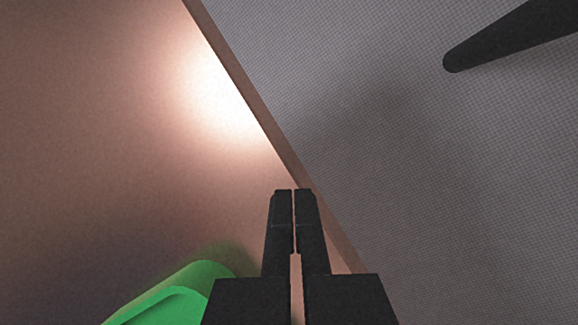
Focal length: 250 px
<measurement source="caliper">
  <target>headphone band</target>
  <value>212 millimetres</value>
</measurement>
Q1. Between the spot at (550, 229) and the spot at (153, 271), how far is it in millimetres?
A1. about 1333 millimetres

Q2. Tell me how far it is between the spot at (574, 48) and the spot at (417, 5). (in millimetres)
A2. about 514 millimetres

